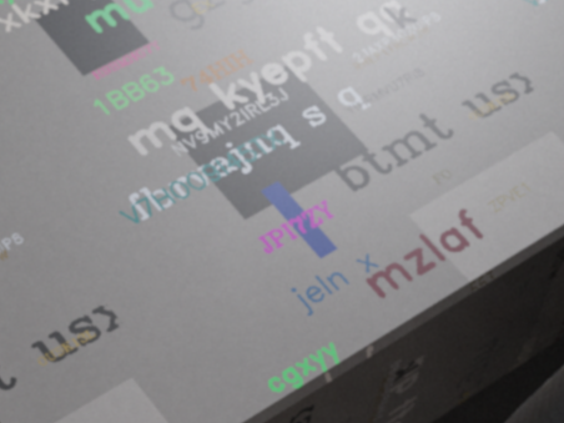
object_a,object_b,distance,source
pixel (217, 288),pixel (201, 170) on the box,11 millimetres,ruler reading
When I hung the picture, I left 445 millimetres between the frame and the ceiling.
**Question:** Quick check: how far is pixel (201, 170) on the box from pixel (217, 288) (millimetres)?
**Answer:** 11

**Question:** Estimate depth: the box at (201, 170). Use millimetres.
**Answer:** 152

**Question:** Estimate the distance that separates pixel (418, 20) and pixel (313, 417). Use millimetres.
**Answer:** 37

